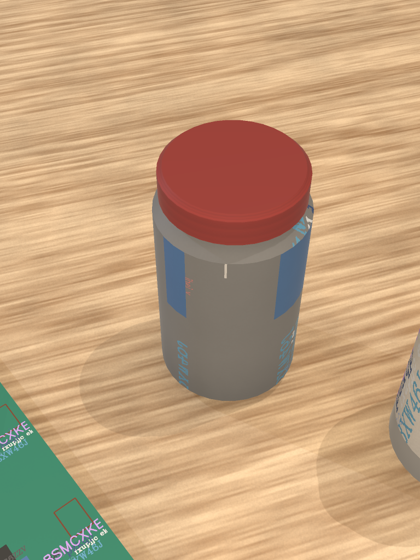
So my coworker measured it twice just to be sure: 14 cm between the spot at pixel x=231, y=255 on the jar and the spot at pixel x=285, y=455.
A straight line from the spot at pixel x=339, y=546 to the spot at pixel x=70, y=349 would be 20 cm long.
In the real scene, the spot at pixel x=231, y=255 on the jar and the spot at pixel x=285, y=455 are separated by 14 cm, point to point.
